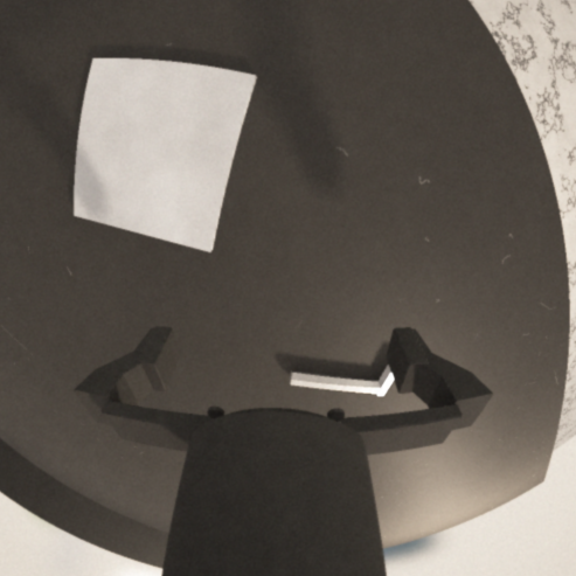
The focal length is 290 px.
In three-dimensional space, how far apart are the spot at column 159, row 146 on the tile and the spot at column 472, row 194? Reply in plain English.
Roughly 15.5cm in a straight line.
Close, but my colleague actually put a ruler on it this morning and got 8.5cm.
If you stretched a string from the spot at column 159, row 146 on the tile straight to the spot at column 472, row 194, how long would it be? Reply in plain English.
Straight line: 8.5cm.
